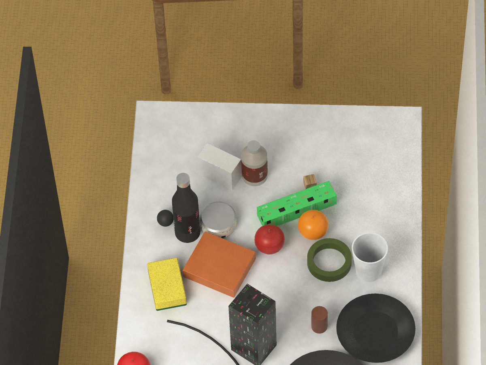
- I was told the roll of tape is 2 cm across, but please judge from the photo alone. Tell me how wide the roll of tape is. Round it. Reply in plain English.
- In reality, the roll of tape is 10 cm wide.
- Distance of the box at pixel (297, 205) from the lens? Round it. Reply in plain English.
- The camera is separated from the box at pixel (297, 205) by 513 cm.
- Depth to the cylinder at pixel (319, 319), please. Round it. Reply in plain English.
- Relative to the camera, the cylinder at pixel (319, 319) sits at a depth of 494 cm.
